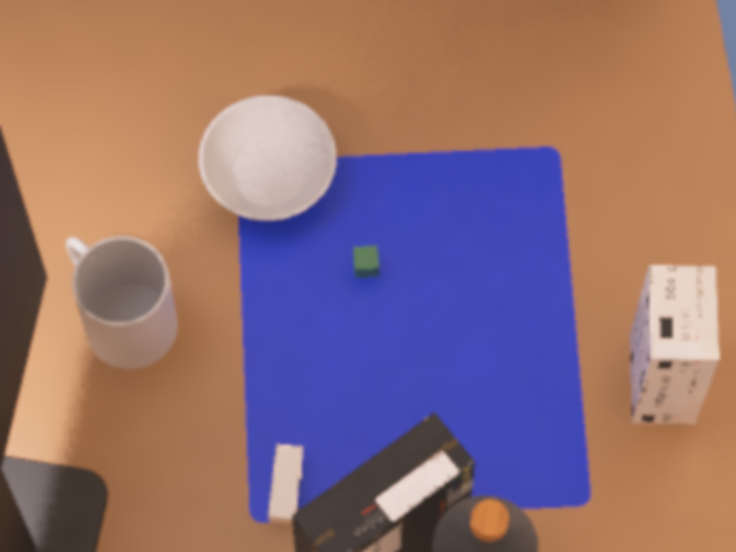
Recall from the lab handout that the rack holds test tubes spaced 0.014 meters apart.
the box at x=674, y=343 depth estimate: 2.16 meters
